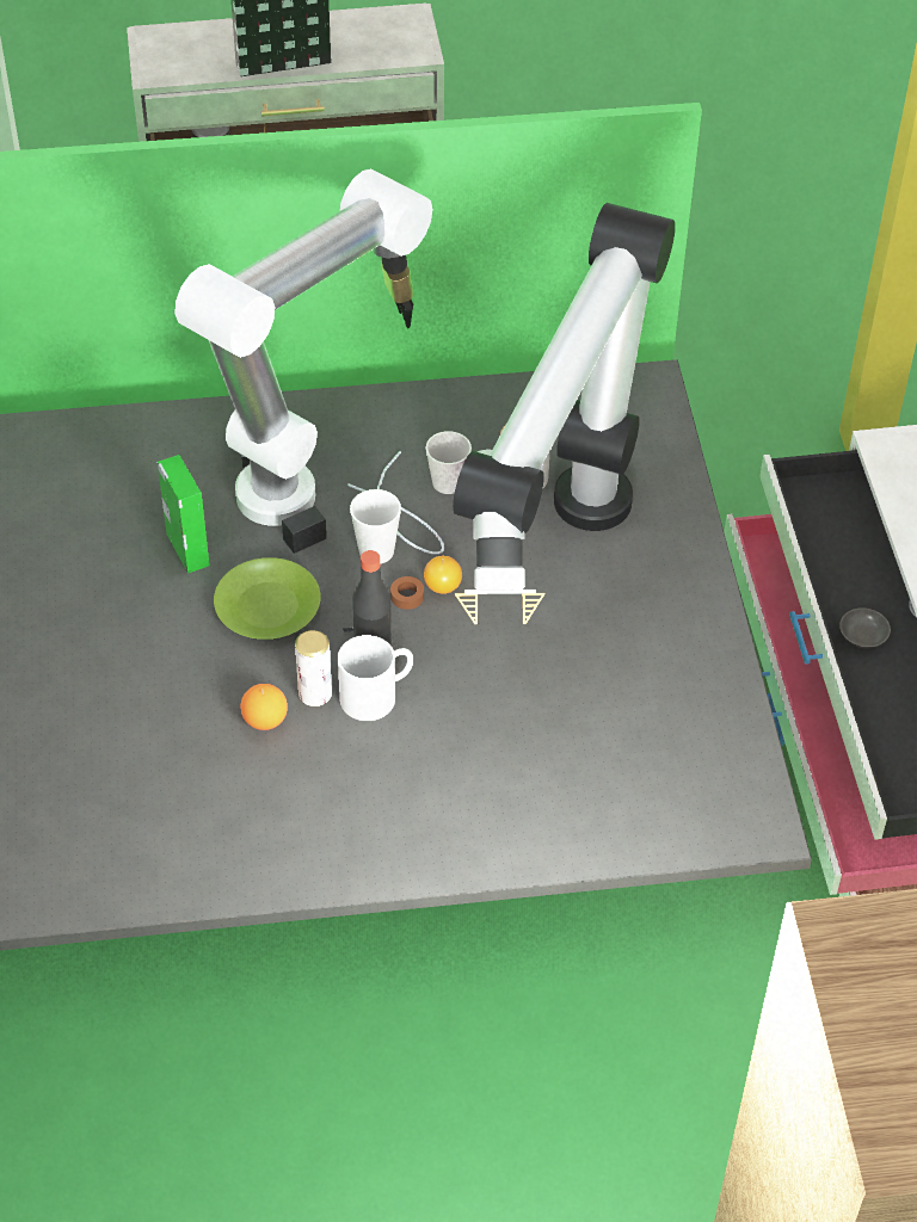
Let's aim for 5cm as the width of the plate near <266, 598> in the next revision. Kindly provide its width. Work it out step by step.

Depth ≈ 372.9 cm
Endpoints: (214, 598), (319, 598)
Span in the image = 319 - 214 = 105 px
Focal length ≈ 2280 px
Physical span = depth · span in the image / focal length = 372.9 · 105 / 2280 = 17.2 cm
